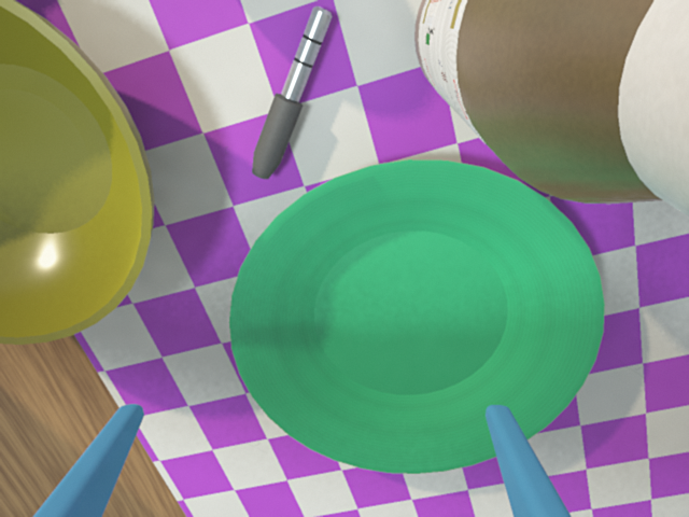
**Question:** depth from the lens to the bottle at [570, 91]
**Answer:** approx. 60 mm

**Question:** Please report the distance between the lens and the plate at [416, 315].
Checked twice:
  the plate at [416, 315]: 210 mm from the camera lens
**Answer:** 210 mm

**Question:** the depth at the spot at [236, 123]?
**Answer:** approx. 183 mm

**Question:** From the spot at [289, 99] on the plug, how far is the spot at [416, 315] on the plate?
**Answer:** approx. 98 mm

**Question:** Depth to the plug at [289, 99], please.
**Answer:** approx. 171 mm

